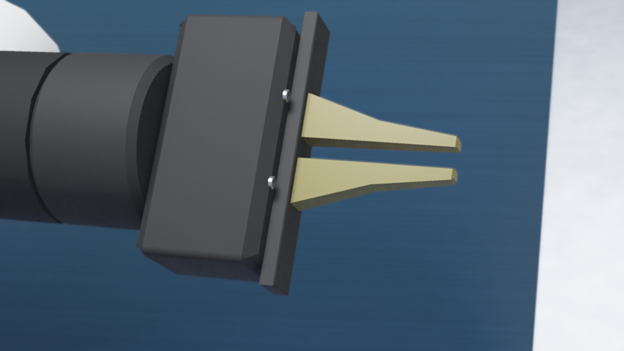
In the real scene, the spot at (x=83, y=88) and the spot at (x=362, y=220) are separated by 367 millimetres, point to point.
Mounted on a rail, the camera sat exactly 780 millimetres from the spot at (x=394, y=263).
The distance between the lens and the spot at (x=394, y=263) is 780 millimetres.
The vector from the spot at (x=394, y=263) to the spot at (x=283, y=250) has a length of 374 millimetres.
